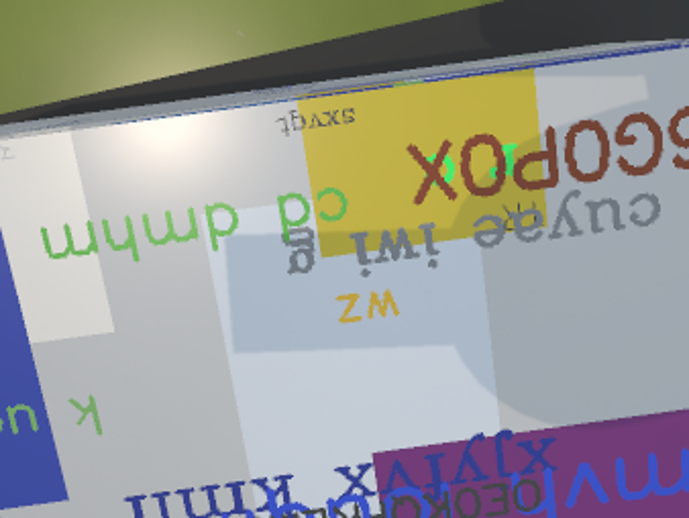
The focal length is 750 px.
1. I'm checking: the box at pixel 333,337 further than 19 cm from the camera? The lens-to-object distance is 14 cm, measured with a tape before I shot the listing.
no
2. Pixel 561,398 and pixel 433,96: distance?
6.2 cm
